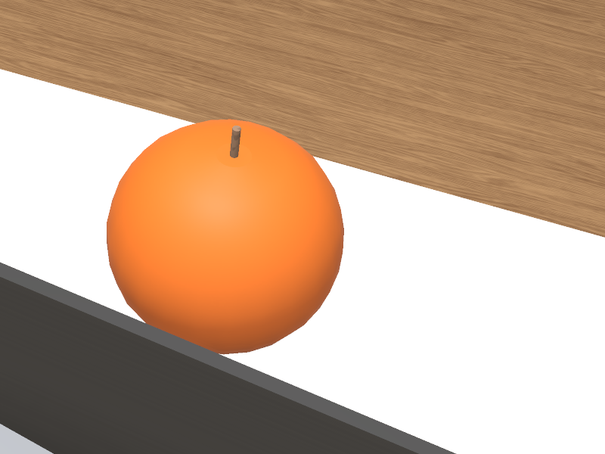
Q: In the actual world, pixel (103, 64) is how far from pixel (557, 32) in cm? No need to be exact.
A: 60 cm
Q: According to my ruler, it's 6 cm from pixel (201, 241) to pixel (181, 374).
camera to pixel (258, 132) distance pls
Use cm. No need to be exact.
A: 40 cm
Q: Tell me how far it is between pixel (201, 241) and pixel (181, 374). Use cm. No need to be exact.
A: 6 cm
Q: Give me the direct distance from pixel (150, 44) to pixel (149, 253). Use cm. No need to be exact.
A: 132 cm
